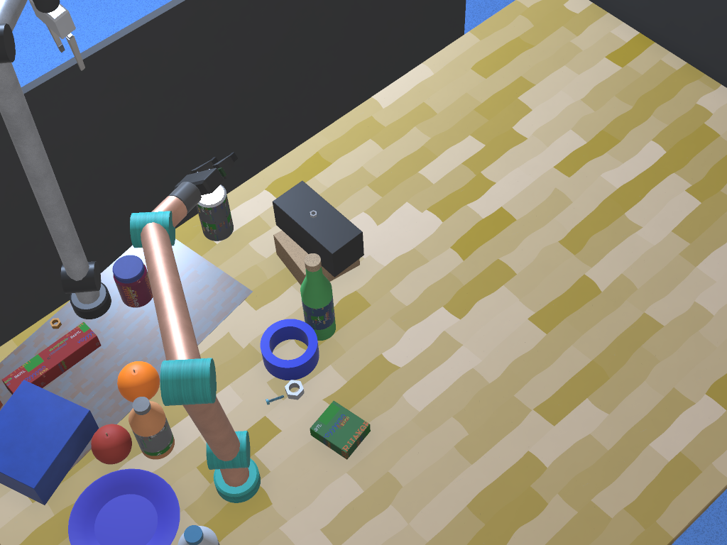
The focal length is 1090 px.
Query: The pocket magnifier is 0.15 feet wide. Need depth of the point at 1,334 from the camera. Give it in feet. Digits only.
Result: 8.7
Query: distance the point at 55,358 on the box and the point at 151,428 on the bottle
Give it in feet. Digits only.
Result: 1
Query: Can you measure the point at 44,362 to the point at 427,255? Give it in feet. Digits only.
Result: 2.6
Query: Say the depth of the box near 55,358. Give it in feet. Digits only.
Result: 6.9
